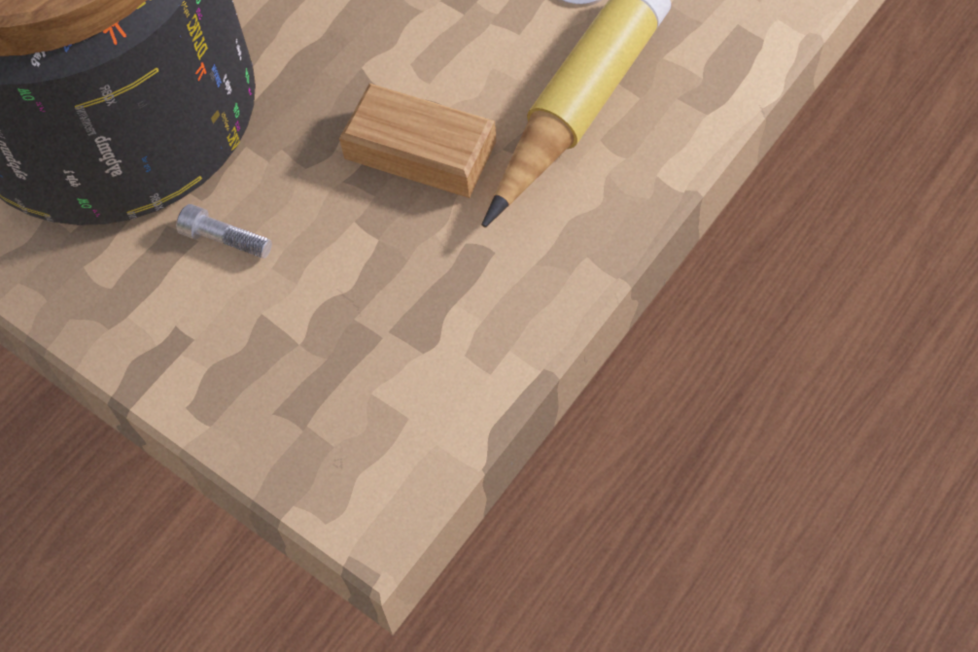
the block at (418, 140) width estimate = 24 millimetres.
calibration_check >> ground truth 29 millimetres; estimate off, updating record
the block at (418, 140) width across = 29 millimetres.
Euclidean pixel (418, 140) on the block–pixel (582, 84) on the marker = 63 millimetres.
